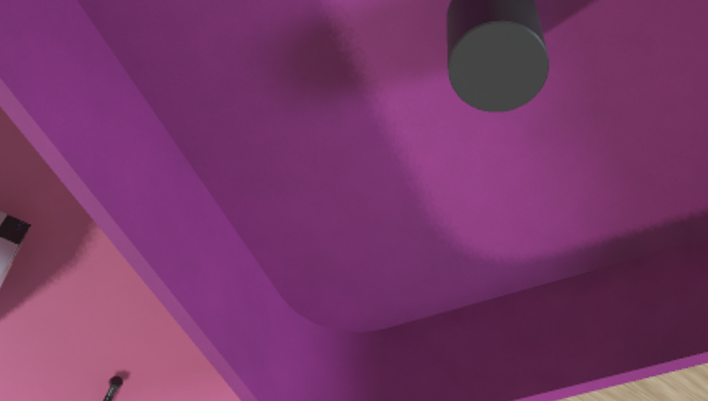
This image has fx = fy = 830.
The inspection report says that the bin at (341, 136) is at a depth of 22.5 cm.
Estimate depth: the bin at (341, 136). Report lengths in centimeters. 22.5
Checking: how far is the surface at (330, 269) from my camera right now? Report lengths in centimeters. 25.4
